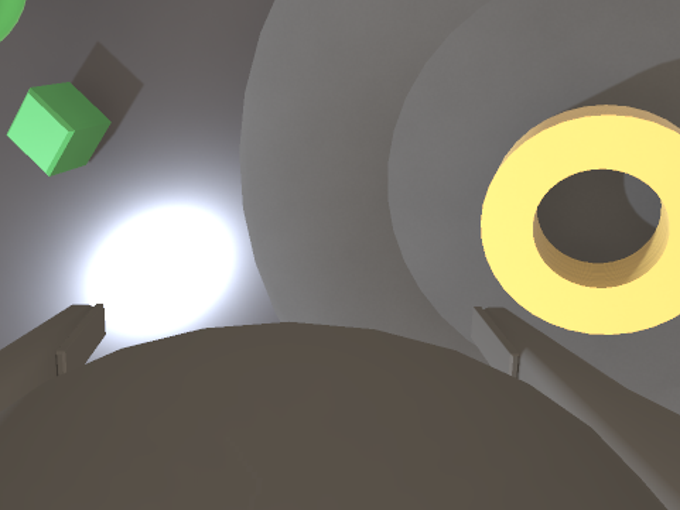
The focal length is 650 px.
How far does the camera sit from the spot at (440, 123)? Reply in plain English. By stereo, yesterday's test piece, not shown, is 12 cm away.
The depth is 19.4 cm.

